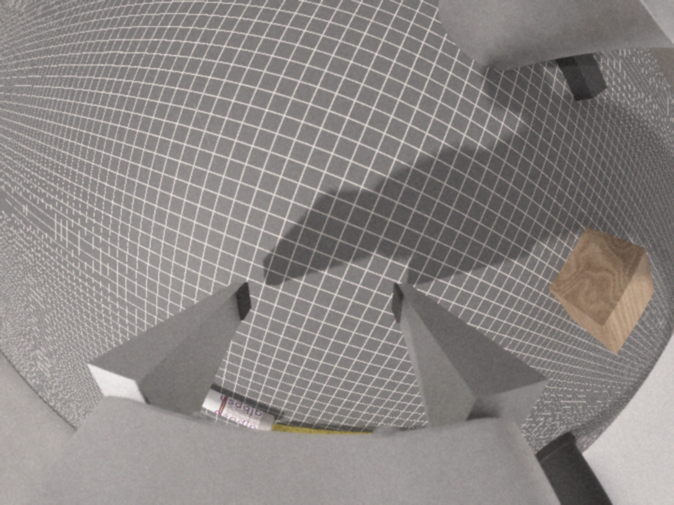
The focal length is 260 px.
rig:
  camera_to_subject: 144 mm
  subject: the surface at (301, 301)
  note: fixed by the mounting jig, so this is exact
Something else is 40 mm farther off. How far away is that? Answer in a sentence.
That would be 184 mm.
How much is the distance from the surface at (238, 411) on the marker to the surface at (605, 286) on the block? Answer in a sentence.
The direct distance between the surface at (238, 411) on the marker and the surface at (605, 286) on the block works out to 260 mm.
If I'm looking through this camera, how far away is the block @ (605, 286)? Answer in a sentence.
The depth of the block @ (605, 286) is 99 mm.
